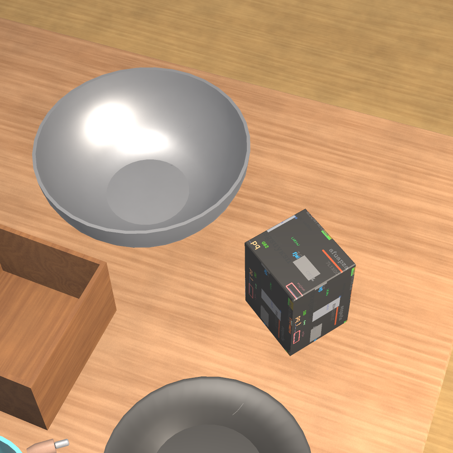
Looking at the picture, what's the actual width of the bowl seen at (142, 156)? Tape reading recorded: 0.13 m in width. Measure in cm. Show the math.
Actual span = 13.0 cm (as stated)
There's nothing to calculate: the width is 13.0 cm.
